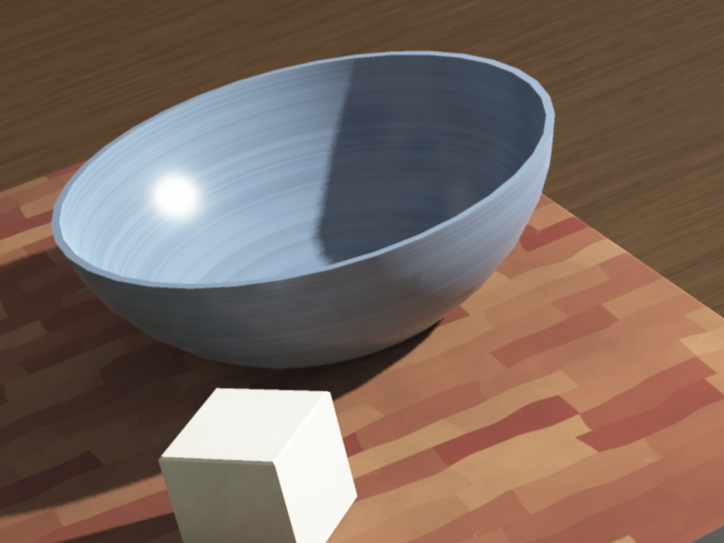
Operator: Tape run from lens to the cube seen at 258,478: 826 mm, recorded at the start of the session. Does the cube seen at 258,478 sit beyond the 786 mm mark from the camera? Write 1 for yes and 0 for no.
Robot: 1
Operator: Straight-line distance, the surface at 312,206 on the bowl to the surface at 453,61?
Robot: 92 mm.
